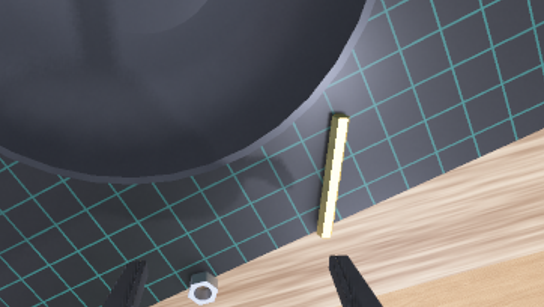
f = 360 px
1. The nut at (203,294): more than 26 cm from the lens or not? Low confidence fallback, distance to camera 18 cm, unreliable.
no
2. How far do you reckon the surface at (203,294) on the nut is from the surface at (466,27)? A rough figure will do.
about 20 cm
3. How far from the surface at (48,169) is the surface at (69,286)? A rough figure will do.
about 12 cm
